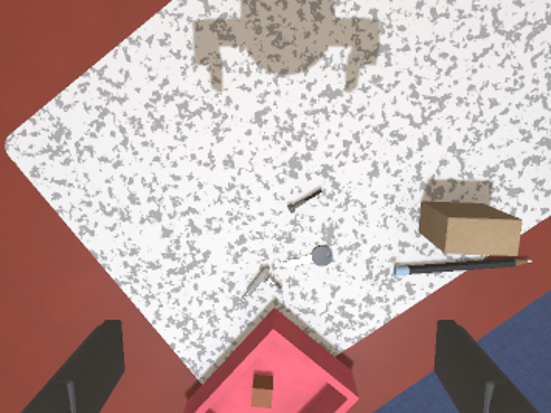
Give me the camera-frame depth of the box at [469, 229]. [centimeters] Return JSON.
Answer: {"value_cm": 32.6}
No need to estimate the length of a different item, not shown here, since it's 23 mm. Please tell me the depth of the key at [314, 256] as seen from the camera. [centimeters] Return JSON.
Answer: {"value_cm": 40.1}
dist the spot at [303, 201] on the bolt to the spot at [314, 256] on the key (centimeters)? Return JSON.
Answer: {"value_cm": 6.3}
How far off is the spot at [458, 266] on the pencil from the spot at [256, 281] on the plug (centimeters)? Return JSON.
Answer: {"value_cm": 21.4}
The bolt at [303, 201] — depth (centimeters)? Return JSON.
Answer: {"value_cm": 38.3}
